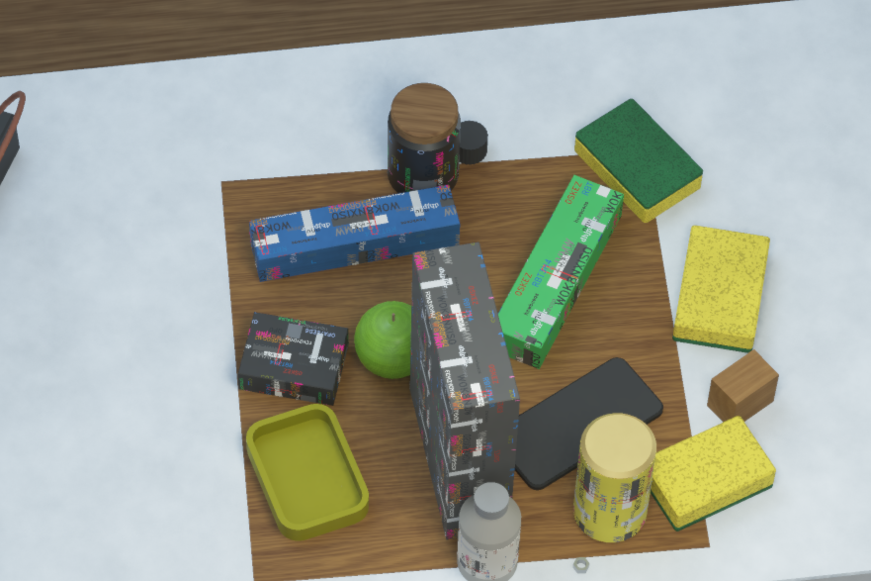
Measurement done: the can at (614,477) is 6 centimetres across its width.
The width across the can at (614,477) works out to 6 centimetres.
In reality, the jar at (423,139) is 6 centimetres wide.
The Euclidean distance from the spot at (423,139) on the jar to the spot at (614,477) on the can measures 38 centimetres.
